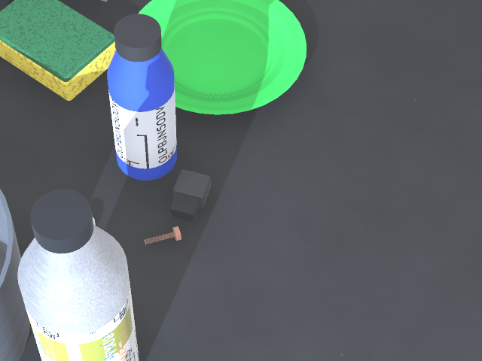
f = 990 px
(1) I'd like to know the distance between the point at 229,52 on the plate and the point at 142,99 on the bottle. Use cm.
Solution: 16.3 cm.
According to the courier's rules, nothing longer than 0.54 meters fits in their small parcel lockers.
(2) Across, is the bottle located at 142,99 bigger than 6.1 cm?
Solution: No.
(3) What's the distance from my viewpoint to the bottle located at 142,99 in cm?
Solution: 65.1 cm.
